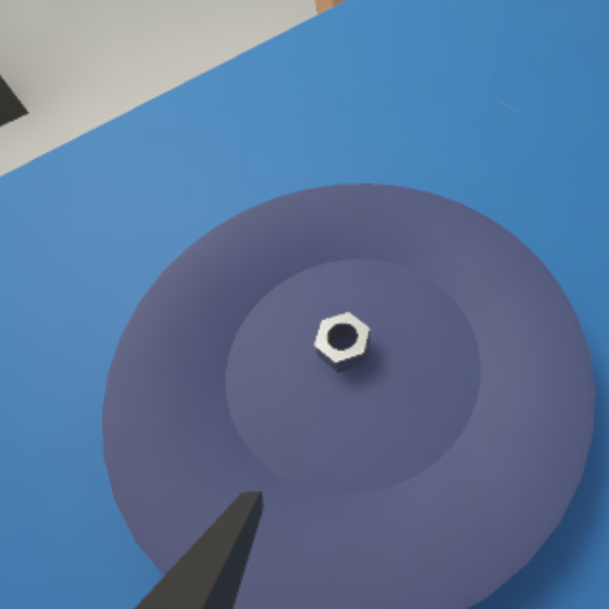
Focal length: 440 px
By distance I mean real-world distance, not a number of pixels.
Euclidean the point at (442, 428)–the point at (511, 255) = 8.2 centimetres
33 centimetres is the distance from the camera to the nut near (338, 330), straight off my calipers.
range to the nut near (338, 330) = 33 centimetres
